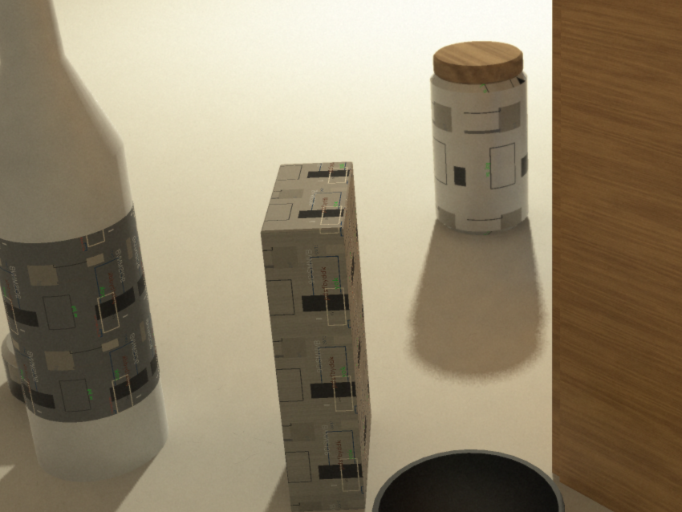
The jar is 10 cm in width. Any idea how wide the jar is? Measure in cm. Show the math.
True size = 10.0 cm (as stated)
Answer: 10.0 cm
